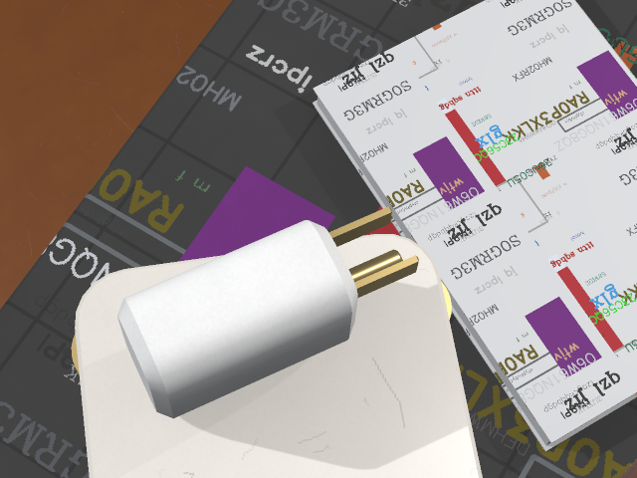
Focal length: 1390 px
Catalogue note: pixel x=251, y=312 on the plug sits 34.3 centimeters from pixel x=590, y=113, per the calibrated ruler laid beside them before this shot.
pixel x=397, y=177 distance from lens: 54 centimeters
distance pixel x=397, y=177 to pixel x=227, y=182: 6.8 centimeters
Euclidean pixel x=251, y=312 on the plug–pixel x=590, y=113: 34.3 centimeters
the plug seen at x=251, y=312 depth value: 23.7 centimeters
